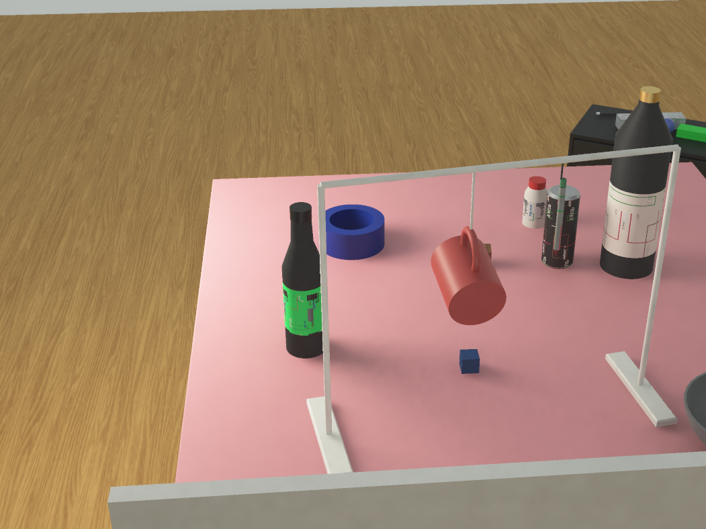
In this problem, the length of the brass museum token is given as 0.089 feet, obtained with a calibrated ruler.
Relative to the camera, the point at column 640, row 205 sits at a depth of 5 feet.
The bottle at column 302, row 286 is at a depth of 5 feet.
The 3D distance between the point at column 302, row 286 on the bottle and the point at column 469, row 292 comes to 1 foot.
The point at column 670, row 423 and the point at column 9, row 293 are 8 feet apart.
